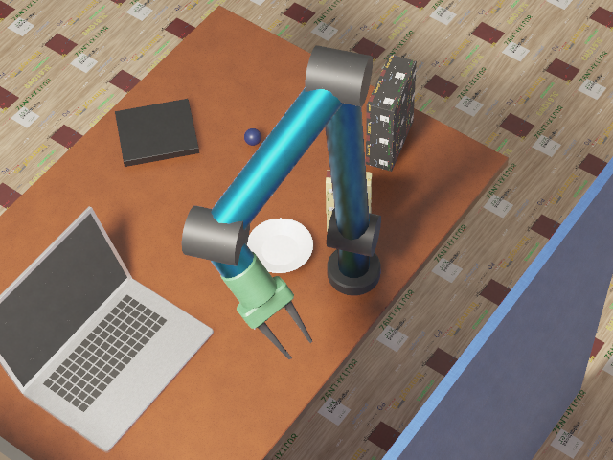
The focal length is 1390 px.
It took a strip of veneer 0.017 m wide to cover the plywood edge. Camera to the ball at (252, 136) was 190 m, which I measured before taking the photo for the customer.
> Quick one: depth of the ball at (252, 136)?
That 190 m doesn't fit this picture. I'd estimate 3.15 m.
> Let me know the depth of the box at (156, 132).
3.18 m.
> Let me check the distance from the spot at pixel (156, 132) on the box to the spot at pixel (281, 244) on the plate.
0.42 m.
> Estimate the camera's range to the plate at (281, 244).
3.02 m.
